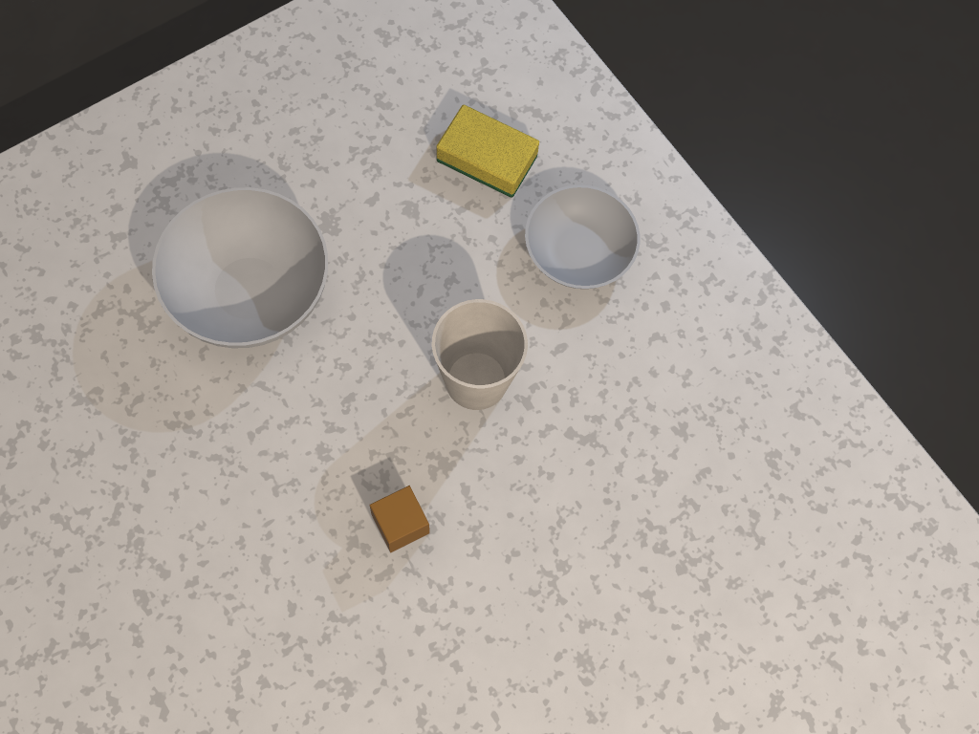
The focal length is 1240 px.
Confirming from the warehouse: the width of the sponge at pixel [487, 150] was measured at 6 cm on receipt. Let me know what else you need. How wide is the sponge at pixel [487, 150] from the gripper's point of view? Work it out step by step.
Real span = 6.0 cm, as given
No estimate is needed, so the answer is 6.0 cm.
